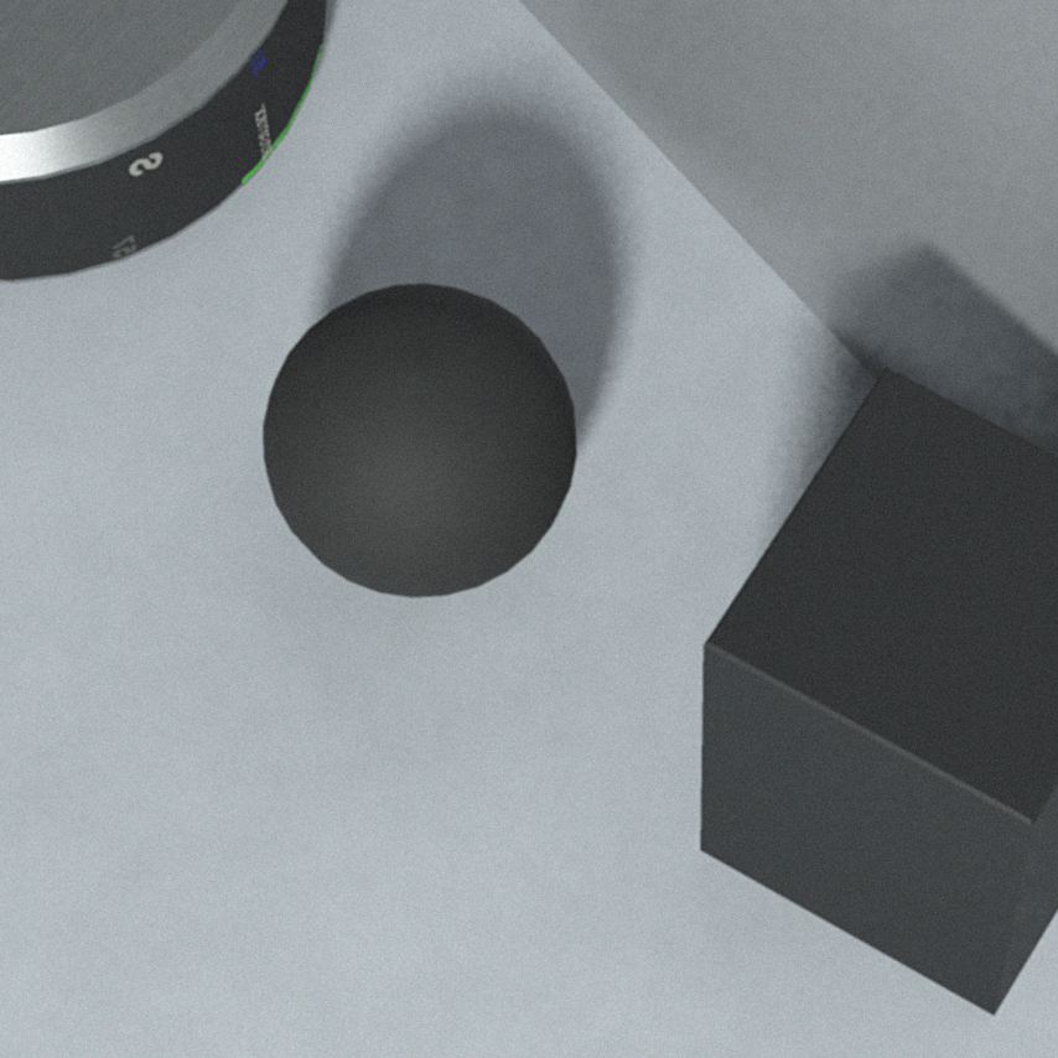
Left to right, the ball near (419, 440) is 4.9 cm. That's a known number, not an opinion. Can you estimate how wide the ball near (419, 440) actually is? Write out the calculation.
Physical span = 4.9 cm (given)
Answer: 4.9 cm
